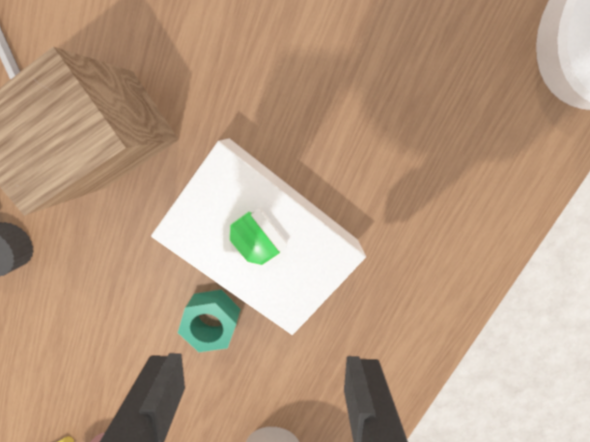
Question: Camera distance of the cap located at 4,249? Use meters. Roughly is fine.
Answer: 0.22

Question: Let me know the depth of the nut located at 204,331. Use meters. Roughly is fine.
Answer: 0.25

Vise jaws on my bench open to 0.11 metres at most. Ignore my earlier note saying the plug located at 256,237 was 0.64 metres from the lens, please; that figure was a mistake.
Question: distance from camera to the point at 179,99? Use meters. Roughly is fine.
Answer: 0.21

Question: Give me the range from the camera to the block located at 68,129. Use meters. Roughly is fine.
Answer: 0.15

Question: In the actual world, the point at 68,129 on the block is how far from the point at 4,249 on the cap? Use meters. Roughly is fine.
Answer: 0.14

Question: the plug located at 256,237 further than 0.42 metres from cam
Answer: Nope

